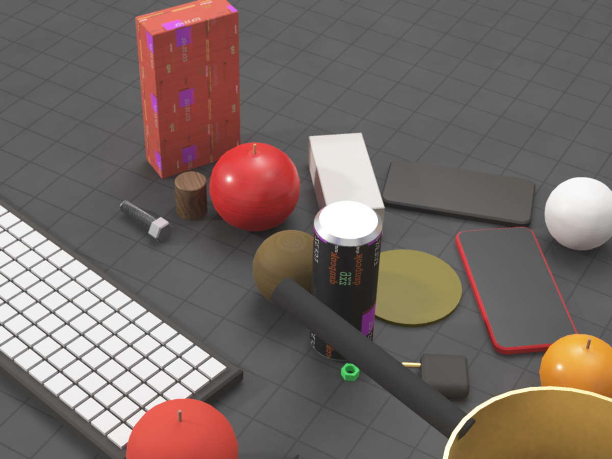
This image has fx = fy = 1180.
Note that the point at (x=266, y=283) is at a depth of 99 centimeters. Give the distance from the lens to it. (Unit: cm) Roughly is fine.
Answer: 99 centimeters
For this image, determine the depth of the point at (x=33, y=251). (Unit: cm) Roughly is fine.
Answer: Approximately 105 centimeters
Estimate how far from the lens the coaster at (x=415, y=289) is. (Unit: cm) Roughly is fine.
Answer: Approximately 104 centimeters
